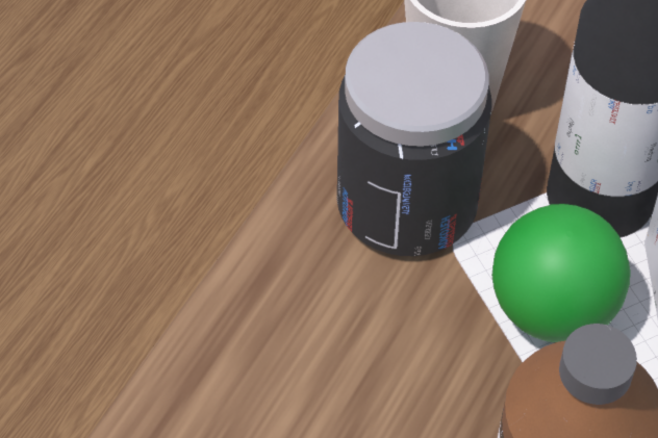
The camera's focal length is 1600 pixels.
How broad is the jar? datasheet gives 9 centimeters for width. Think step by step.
Actual span = 9.0 cm (given)
So the width is 9.0 cm.
